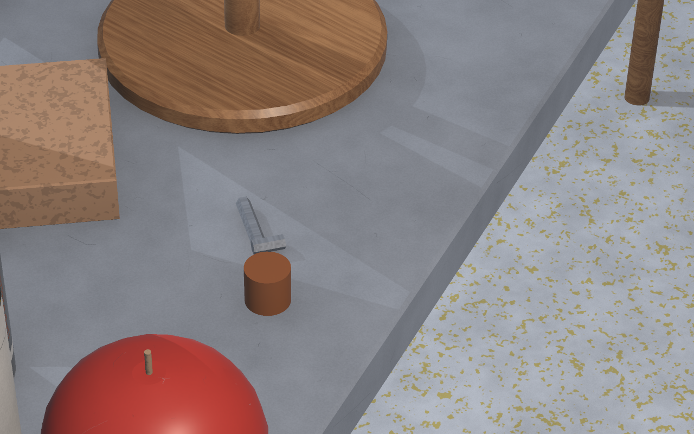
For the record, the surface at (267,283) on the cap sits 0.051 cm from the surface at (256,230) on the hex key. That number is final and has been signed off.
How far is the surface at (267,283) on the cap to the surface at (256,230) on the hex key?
That 0.051 cm doesn't fit this picture. I'd estimate 0.051 m.
